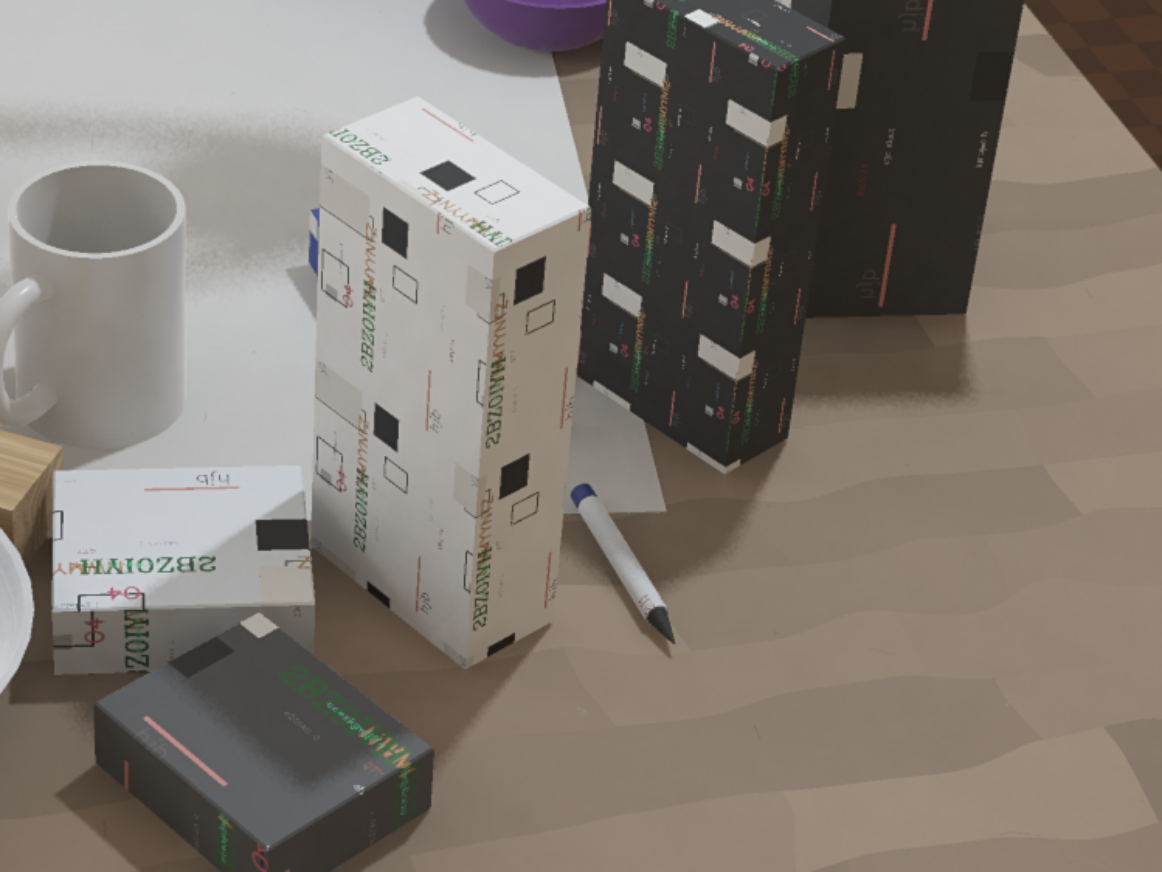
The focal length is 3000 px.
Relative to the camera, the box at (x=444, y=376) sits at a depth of 99.1 centimeters.
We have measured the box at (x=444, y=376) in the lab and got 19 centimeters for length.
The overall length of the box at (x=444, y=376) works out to 19 centimeters.
